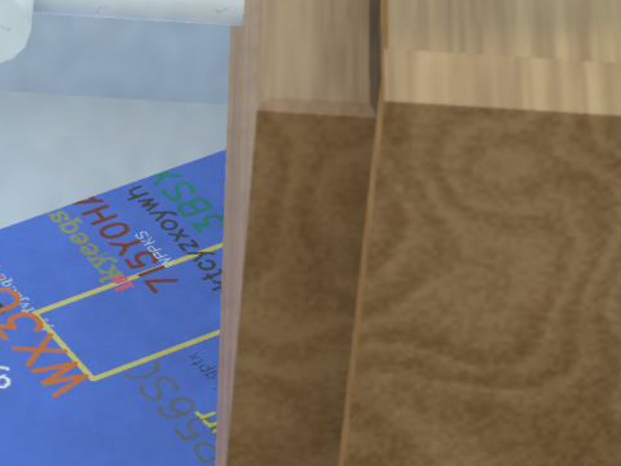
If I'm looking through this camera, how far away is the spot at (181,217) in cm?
approx. 56.9 centimetres
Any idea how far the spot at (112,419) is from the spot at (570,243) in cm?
approx. 13.2 centimetres
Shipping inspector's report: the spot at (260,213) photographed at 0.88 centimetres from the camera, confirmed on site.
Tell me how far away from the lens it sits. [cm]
0.88 centimetres can't be right. It looks like about 43.1 centimetres.
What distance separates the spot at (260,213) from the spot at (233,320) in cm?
approx. 3.2 centimetres
